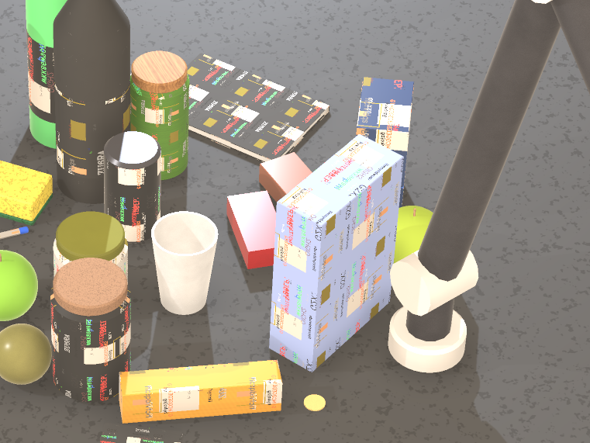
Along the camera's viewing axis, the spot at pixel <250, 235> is 9.5 ft out.
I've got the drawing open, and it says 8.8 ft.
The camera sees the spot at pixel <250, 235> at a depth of 8.8 ft.
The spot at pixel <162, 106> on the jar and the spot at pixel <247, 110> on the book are 0.6 ft apart.
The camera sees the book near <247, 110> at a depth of 9.4 ft.
